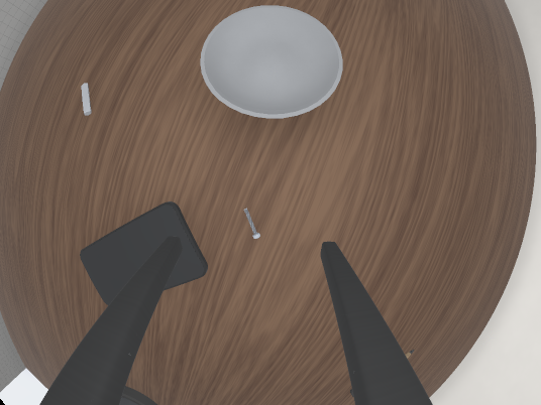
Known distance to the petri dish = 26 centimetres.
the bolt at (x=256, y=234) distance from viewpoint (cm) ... 16.6
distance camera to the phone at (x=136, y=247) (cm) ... 15.9
